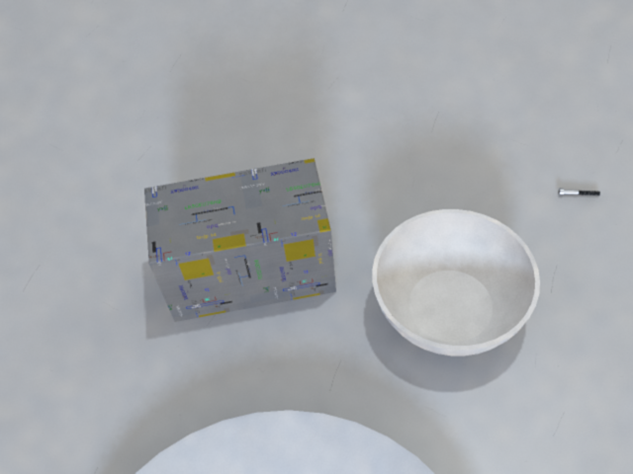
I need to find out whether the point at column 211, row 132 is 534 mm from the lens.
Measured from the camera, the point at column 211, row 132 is 670 mm away.
